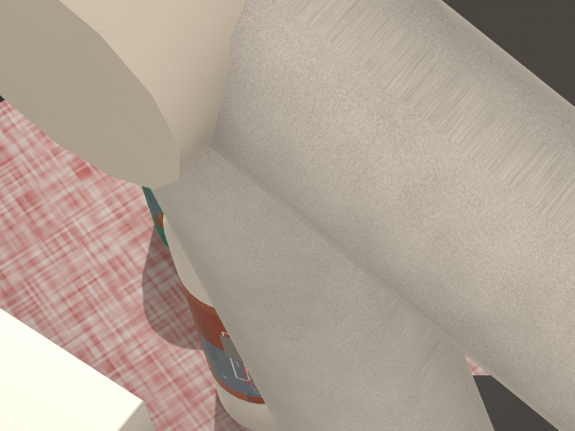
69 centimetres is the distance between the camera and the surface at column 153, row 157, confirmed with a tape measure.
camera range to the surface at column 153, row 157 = 69 centimetres
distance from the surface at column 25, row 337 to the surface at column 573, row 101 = 104.7 centimetres
